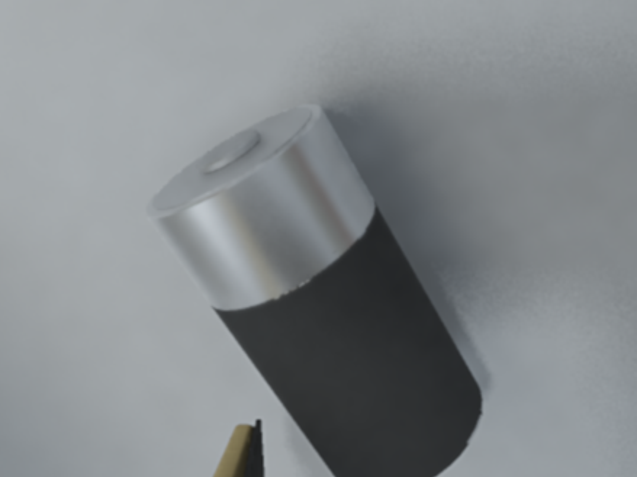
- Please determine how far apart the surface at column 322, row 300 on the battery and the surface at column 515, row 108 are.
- In the real scene, the surface at column 322, row 300 on the battery and the surface at column 515, row 108 are separated by 40 mm, point to point.
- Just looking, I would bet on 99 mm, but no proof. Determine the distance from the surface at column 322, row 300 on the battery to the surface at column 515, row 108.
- Taking depth into account, the surface at column 322, row 300 on the battery and the surface at column 515, row 108 are 40 mm apart.
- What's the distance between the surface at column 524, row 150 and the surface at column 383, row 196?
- The 3D distance between the surface at column 524, row 150 and the surface at column 383, row 196 comes to 22 mm.
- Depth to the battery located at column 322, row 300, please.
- The battery located at column 322, row 300 has a depth from the camera of 84 mm.
